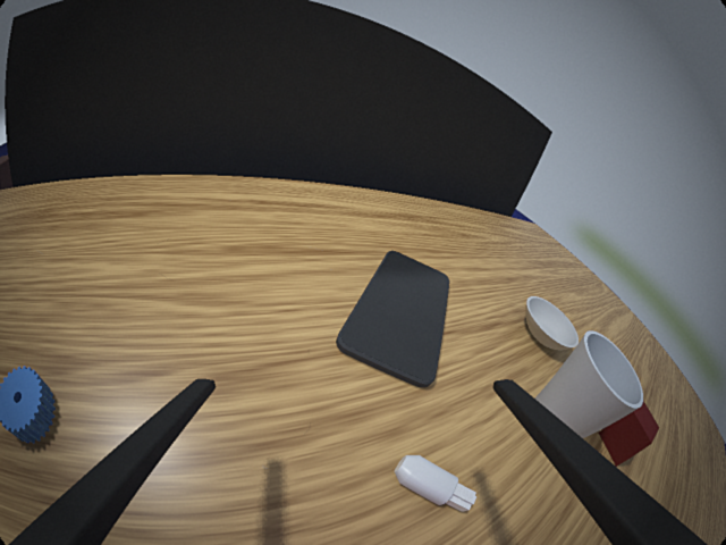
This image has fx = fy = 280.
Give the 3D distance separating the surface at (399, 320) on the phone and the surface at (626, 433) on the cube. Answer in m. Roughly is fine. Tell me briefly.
Approximately 0.24 m.

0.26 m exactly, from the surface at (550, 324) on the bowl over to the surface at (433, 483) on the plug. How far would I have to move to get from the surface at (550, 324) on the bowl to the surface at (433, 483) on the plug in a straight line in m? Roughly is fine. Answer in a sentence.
It comes to 0.26 m.

